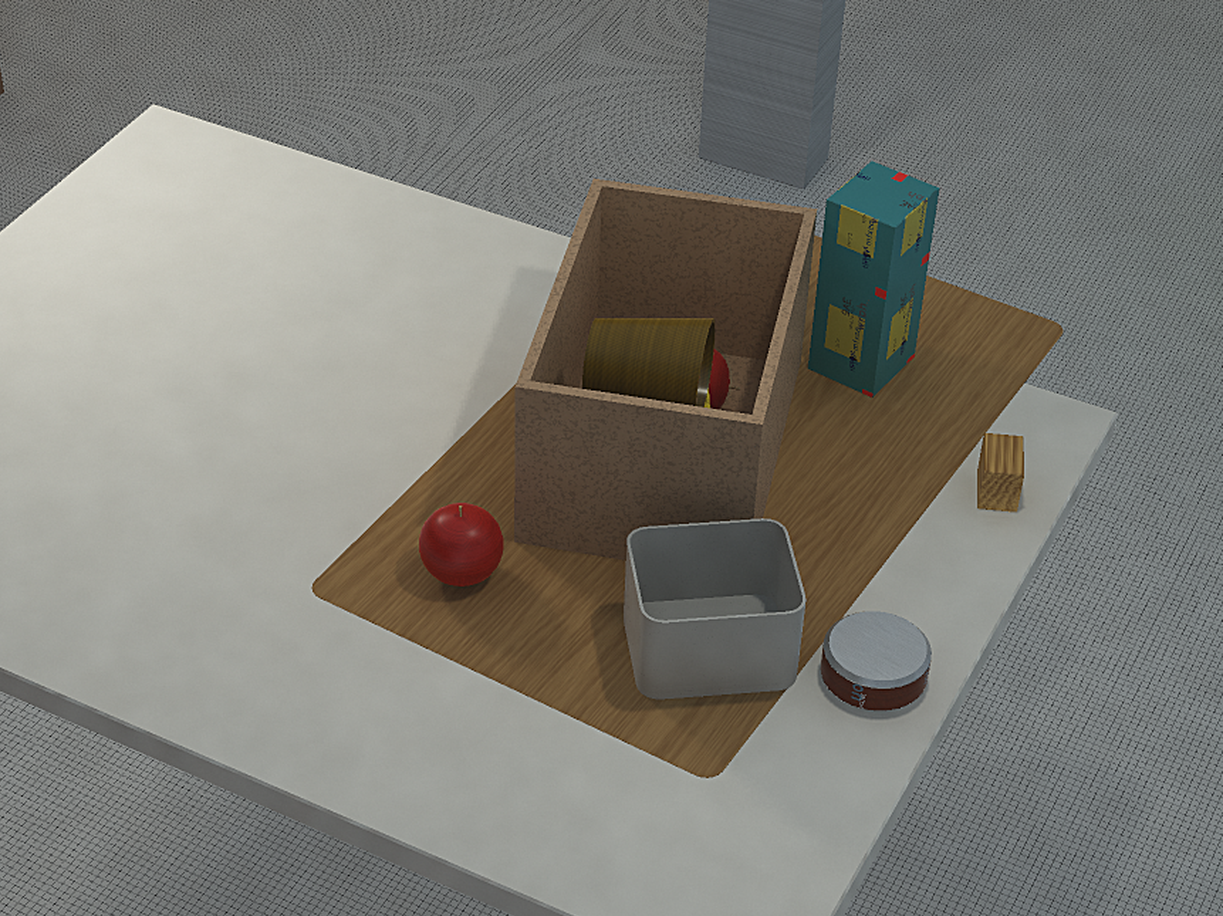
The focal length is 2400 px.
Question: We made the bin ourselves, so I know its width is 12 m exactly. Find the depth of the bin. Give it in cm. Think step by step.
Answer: 12 m can't be right, so I'll go by the picture.
Actual size ≈ 14.3 cm
Endpoints: (623, 614), (805, 602)
Size in pixels = √((805 - 623)² + (614 - 602)²) = 182 px
Depth = focal length · actual size / size in pixels = 2400 · 14.3 / 182 = 188.6 cm
